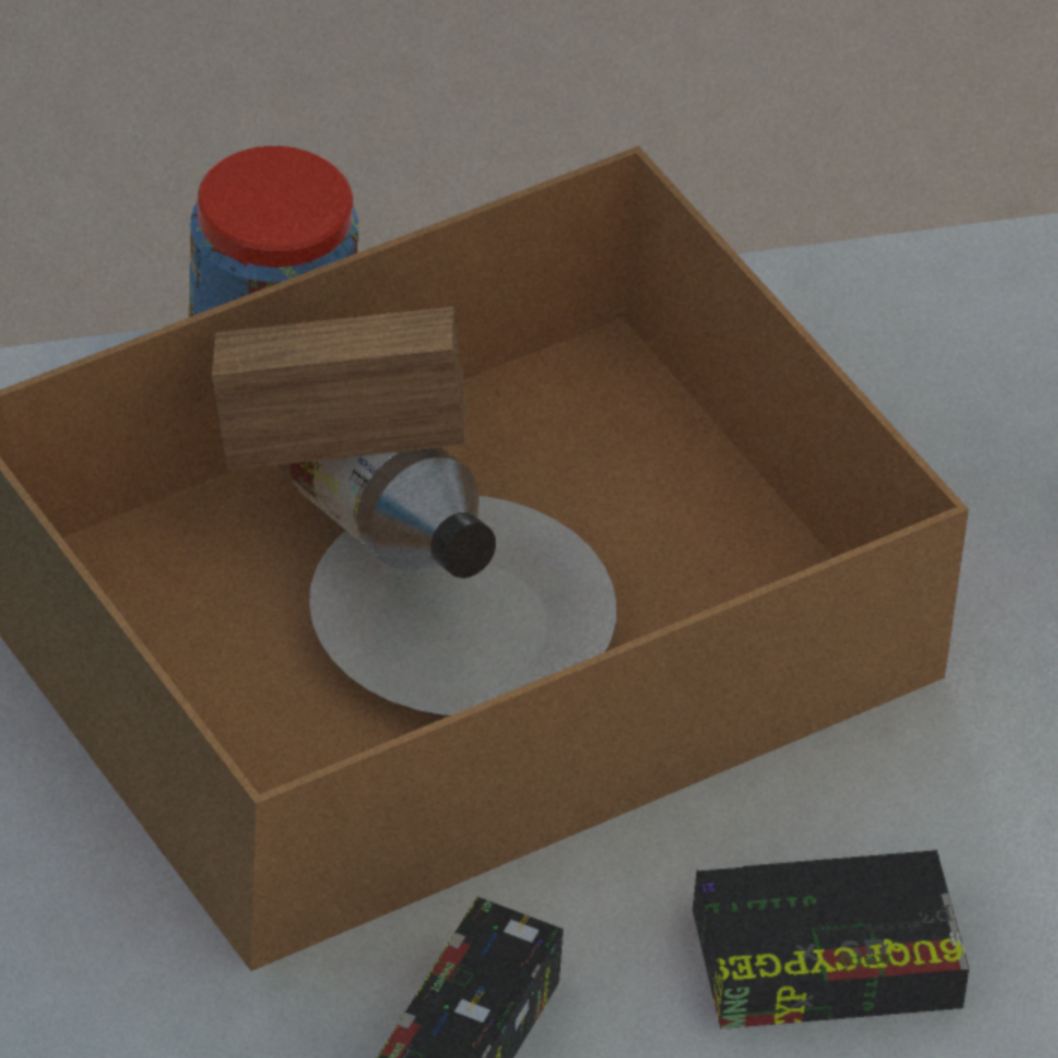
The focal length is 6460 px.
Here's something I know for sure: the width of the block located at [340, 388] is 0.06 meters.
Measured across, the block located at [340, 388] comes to 0.06 meters.
